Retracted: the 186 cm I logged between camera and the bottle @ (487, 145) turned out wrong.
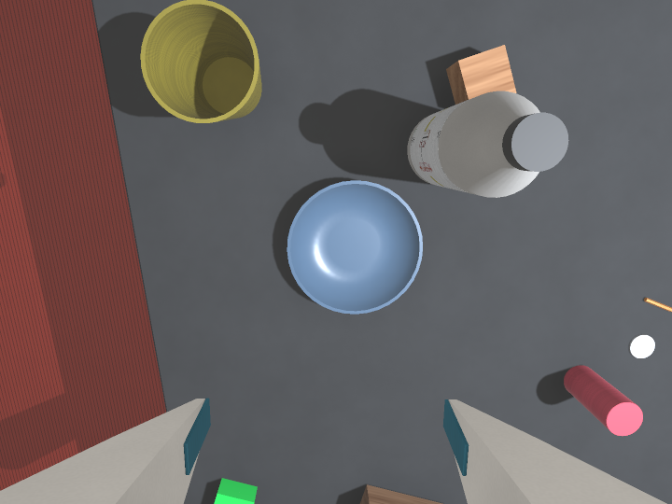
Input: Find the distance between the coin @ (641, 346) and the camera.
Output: The coin @ (641, 346) sits about 49 cm away.
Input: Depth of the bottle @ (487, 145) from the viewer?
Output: The depth is 27.7 cm.
